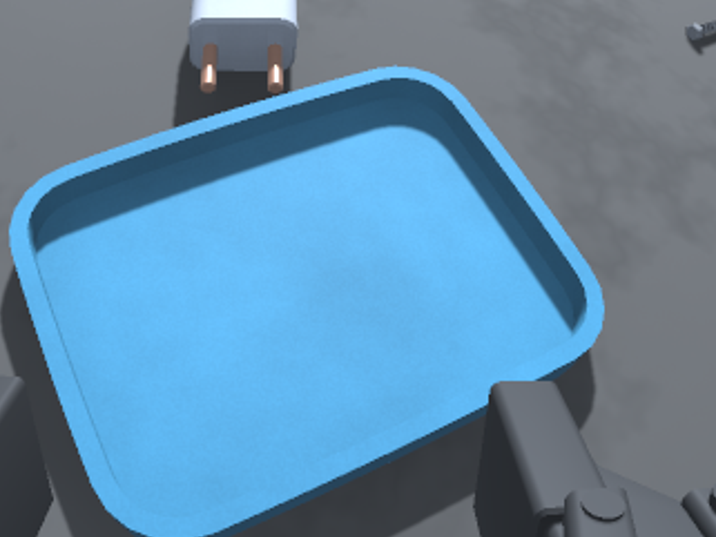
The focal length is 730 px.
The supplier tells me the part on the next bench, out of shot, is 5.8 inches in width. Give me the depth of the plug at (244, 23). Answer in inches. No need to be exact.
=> 8 inches
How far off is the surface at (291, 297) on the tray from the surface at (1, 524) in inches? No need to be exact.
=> 4 inches
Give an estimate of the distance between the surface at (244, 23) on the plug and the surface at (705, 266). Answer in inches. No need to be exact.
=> 6 inches
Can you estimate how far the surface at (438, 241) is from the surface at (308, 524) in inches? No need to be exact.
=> 3 inches
